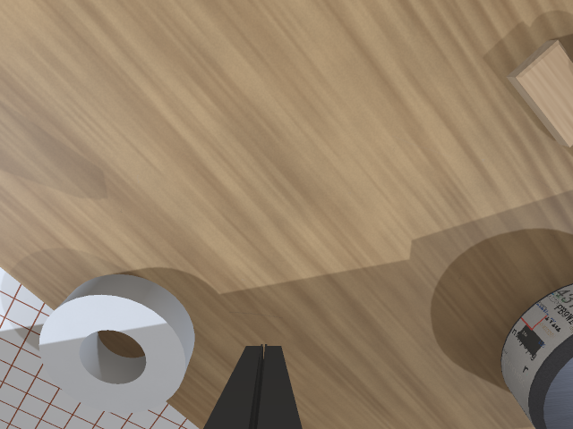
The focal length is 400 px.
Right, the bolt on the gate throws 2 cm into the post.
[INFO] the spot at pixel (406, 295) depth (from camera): 20 cm
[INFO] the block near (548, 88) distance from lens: 15.6 cm
